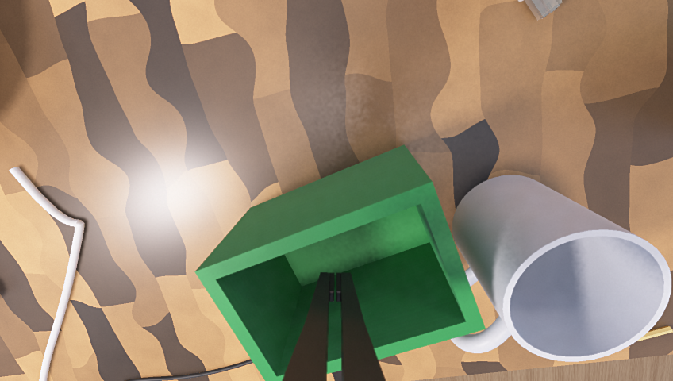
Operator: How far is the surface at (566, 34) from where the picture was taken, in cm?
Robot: roughly 19 cm
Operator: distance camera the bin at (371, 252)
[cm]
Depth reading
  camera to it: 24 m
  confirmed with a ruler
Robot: It looks closer to 24.2 cm, so I'd double-check that 24 m.
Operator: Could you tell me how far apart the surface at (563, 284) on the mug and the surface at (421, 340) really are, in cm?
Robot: roughly 10.8 cm
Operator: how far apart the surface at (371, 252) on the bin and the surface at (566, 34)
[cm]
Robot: roughly 18.6 cm
